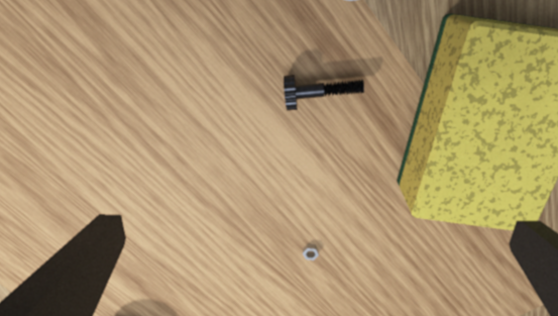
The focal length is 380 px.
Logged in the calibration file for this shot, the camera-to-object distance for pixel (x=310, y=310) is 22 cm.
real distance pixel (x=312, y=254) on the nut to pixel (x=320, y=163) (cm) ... 5.3
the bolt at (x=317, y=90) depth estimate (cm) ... 15.2
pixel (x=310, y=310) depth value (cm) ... 22
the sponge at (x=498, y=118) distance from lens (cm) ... 13.3
